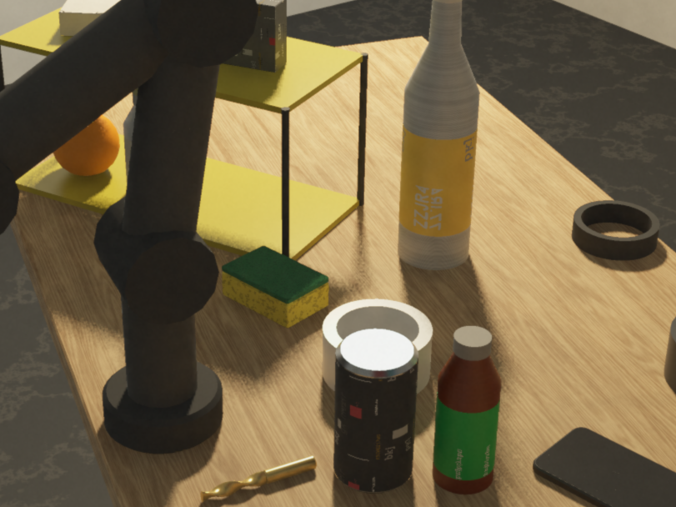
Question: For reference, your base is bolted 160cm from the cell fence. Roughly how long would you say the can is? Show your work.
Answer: Depth ≈ 113.3 cm
Endpoints: (374, 493), (377, 329)
Size in pixels = √((377 - 374)² + (493 - 329)²) = 164 px
Focal length ≈ 1400 px
True size = depth × size in pixels / focal length = 113.3 × 164 / 1400 = 13.3 cm
